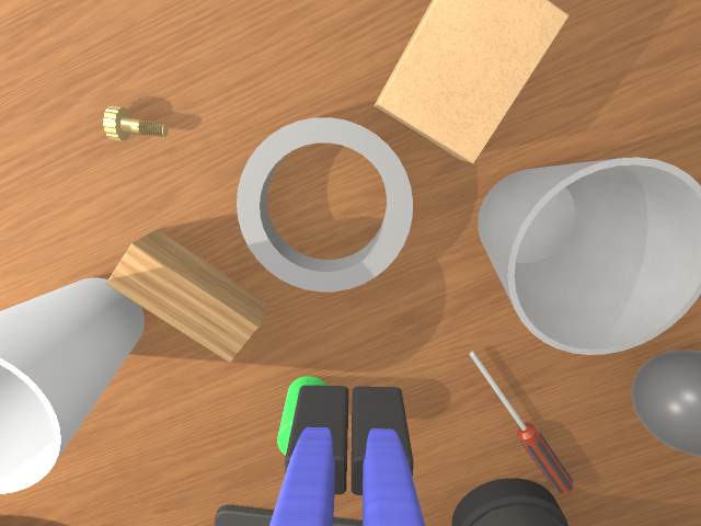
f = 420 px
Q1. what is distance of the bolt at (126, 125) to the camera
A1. About 237 millimetres.

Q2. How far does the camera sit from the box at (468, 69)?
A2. About 205 millimetres.

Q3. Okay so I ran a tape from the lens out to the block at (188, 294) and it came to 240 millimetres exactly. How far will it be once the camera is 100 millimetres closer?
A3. 140 millimetres.

